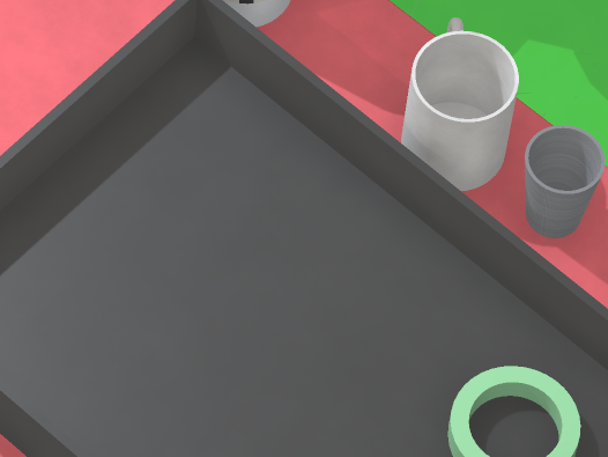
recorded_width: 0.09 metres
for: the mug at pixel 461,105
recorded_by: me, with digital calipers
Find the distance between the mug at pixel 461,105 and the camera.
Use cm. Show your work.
Actual span ≈ 9.0 cm (as stated)
Edge pixels: (408, 94), (512, 114)
Span in the image = sqrt((512 - 408)^2 + (114 - 94)^2) = 106 px
Focal length ≈ 4990 px
Depth = focal length * actual span / span in the image = 4990 * 9.0 / 106 = 423.7 cm
